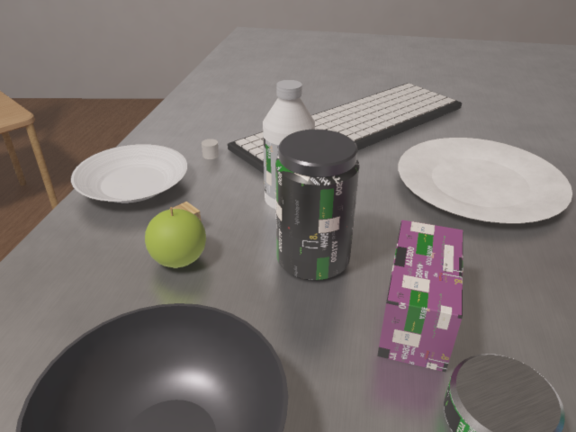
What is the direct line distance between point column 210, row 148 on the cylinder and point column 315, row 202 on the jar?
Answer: About 32.6 cm
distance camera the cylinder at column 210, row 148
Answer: About 75.5 cm
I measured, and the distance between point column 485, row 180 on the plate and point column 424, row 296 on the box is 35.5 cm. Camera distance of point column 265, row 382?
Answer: About 39.5 cm
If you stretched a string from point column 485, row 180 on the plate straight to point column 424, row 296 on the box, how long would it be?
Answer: 35.5 cm
